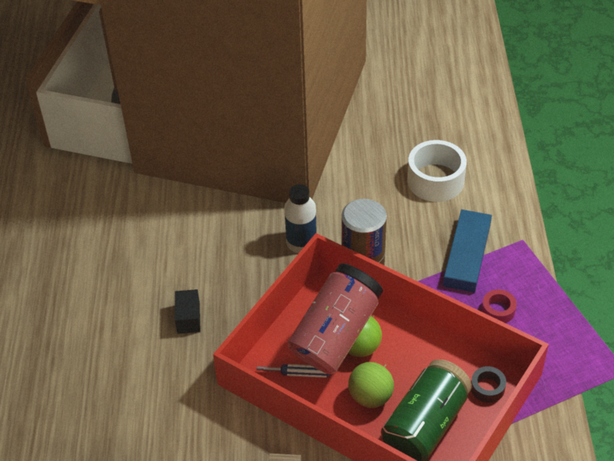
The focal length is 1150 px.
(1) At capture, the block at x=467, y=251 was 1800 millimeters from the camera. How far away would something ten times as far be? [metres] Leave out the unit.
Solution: 18
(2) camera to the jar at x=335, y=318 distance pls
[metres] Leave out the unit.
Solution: 1.59
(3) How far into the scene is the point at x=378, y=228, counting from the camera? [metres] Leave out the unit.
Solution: 1.71
